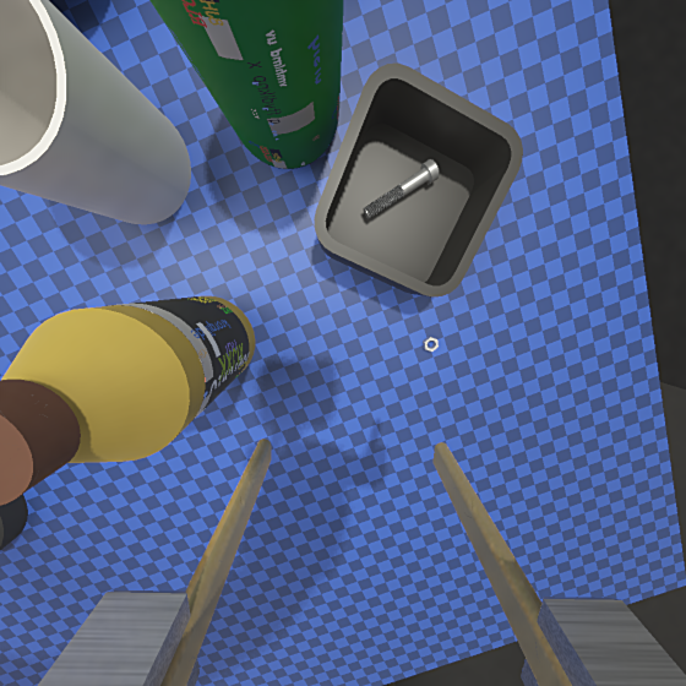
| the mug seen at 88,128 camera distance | 0.105 metres |
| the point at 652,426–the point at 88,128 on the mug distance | 0.408 metres |
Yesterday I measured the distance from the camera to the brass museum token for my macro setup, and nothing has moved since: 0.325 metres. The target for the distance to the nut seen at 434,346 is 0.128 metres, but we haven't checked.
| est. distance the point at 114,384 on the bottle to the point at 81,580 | 0.295 metres |
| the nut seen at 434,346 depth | 0.202 metres |
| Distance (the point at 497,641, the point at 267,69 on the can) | 0.475 metres |
